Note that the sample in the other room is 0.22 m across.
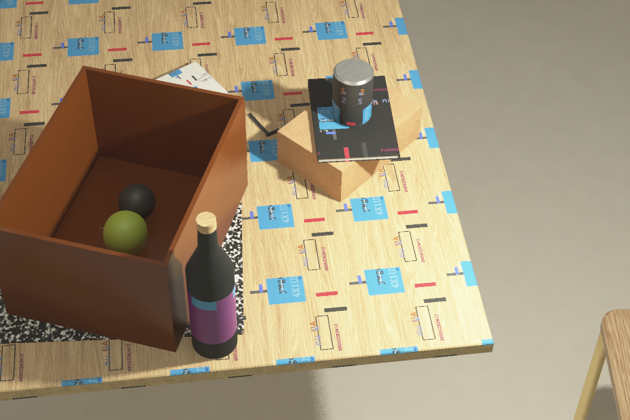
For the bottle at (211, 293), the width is 0.07 m.
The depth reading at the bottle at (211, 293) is 1.9 m.
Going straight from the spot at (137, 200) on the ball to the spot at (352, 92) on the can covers 0.43 m.
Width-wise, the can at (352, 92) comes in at 0.07 m.
